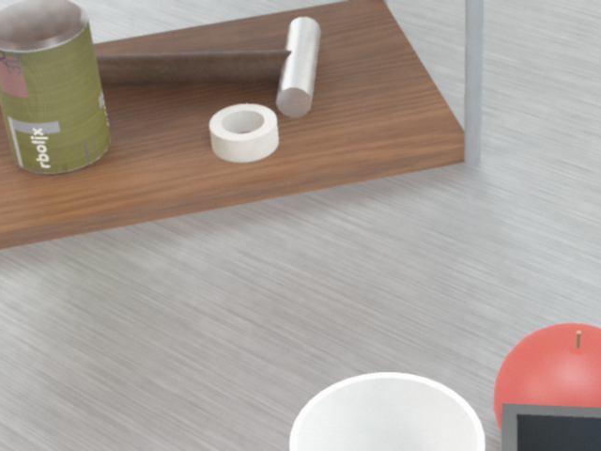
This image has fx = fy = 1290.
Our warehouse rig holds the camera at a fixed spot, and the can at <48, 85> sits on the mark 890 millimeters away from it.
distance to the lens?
890 millimeters
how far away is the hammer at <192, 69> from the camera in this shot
around 1011 millimeters
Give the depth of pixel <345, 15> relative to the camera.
around 1103 millimeters
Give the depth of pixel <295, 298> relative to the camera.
around 832 millimeters
